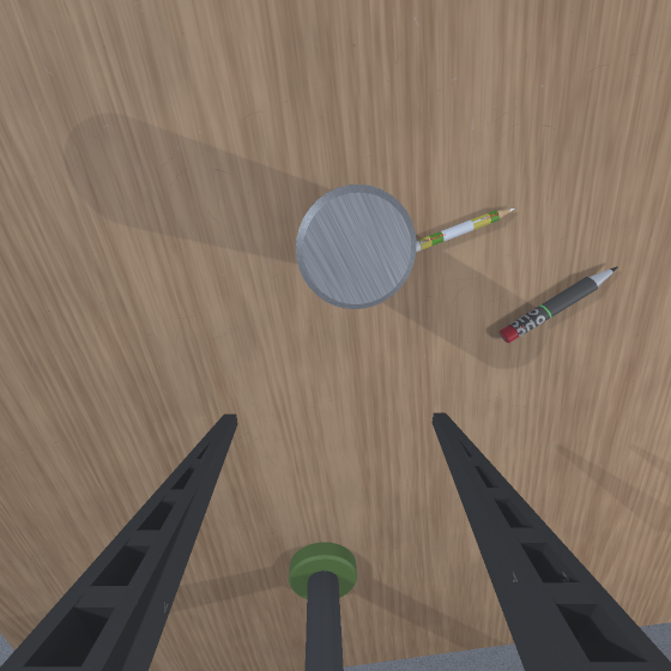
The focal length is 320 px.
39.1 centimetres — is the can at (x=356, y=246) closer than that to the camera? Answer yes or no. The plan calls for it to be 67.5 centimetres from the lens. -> Yes
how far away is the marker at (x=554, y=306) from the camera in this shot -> About 30.5 centimetres
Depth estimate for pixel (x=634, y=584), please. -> About 48.8 centimetres
